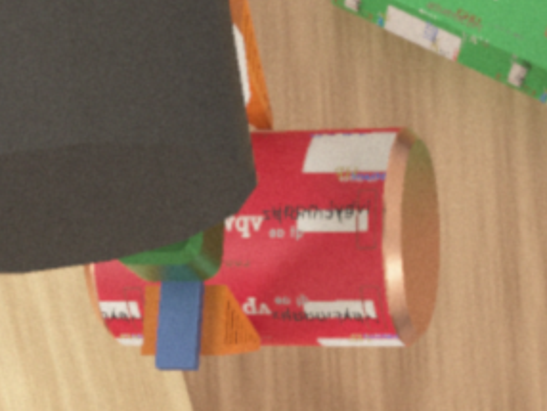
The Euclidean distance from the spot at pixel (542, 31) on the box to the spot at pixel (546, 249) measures 9.5 cm.
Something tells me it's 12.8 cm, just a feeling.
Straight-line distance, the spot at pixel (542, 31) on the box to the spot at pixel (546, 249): 9.5 cm.
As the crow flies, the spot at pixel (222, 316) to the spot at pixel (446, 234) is 31.5 cm.
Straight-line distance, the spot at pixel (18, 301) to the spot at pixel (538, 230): 22.9 cm.
